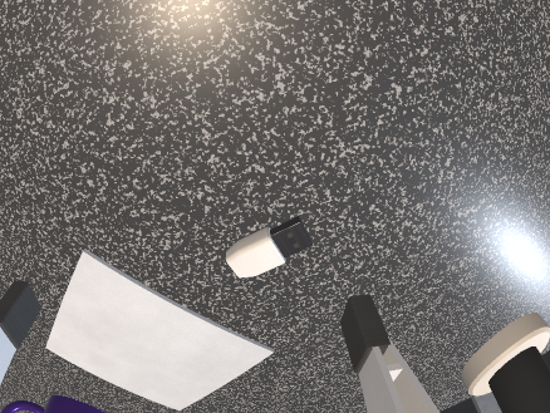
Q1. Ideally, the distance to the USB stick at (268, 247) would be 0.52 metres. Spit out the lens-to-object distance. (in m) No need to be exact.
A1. 0.11 metres.

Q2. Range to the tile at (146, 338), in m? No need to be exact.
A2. 0.14 metres.

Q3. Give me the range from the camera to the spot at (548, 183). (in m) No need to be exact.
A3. 0.12 metres.

